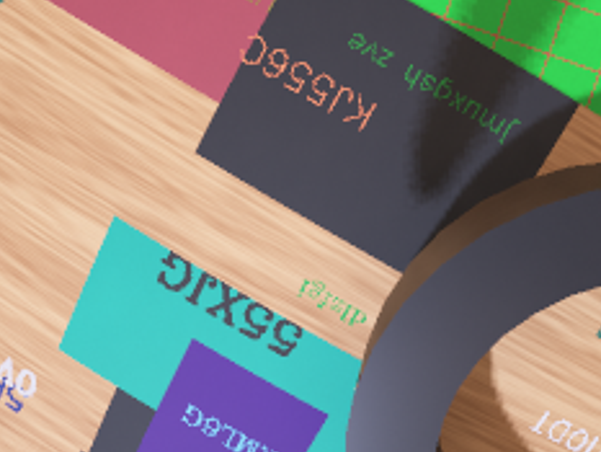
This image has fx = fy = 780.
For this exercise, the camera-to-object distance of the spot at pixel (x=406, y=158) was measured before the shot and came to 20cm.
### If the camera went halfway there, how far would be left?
10cm.

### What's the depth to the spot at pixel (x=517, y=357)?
20.8cm.

